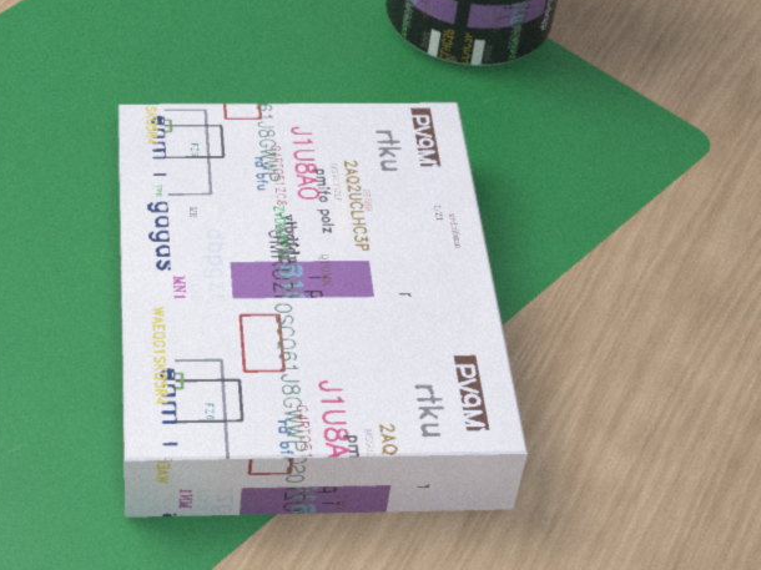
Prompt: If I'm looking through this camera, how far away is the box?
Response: 650 mm

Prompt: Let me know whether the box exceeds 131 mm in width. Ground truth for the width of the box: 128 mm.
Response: No

